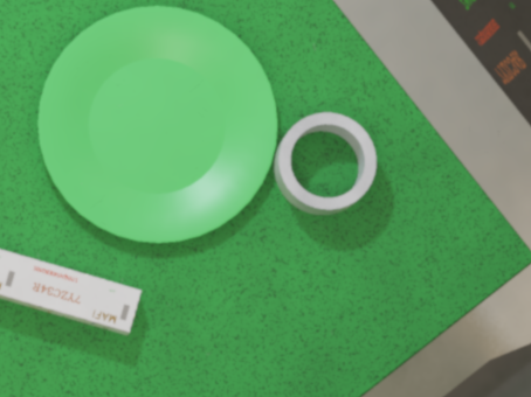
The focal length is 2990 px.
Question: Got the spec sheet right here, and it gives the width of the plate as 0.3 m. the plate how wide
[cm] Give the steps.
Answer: Physical size = 30.0 cm (given)
So the width is 30.0 cm.
